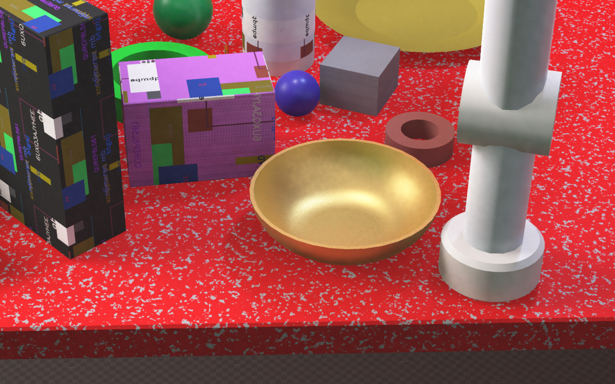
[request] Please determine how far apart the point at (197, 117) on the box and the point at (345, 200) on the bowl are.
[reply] 132 mm
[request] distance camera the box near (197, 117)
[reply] 979 mm
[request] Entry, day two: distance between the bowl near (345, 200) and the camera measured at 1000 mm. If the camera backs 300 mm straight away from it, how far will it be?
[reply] 1300 mm
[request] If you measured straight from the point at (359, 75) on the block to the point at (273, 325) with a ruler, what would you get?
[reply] 293 mm
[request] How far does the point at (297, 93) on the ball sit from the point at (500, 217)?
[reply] 269 mm
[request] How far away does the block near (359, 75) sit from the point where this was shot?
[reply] 1095 mm
